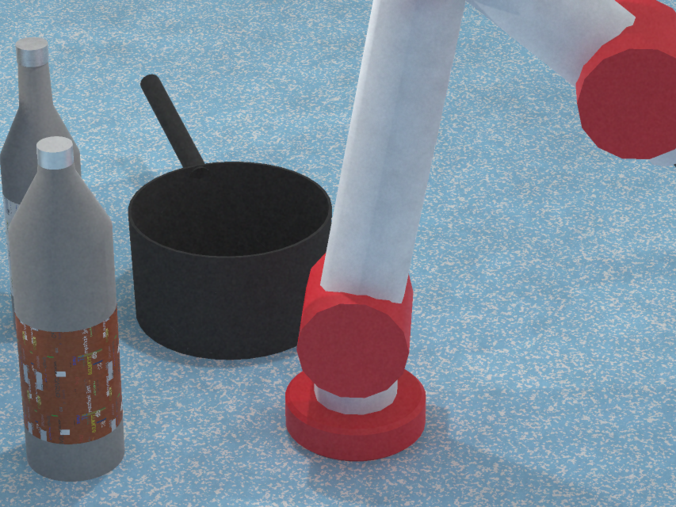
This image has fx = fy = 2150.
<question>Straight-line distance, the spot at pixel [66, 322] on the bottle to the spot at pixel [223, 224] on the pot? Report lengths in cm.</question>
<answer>42</answer>
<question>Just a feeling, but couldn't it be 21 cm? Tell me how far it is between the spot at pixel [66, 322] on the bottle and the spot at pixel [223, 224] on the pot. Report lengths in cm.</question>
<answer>42</answer>
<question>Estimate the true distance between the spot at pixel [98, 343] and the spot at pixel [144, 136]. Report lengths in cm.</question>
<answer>69</answer>
